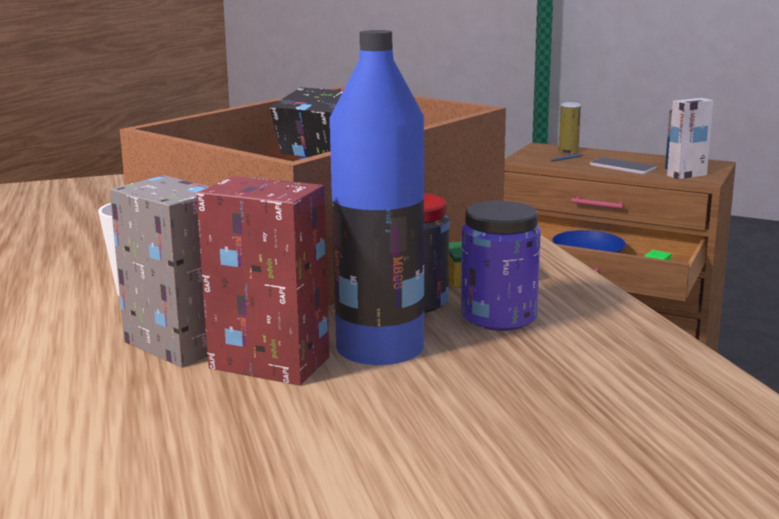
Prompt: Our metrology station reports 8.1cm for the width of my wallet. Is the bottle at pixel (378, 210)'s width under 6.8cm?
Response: No.

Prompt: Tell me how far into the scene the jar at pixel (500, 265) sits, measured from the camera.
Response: The jar at pixel (500, 265) sits about 93cm away.

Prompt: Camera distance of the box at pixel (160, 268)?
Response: The depth is 86.9cm.

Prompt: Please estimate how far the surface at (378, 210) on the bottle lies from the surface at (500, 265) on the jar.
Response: roughly 16.2cm

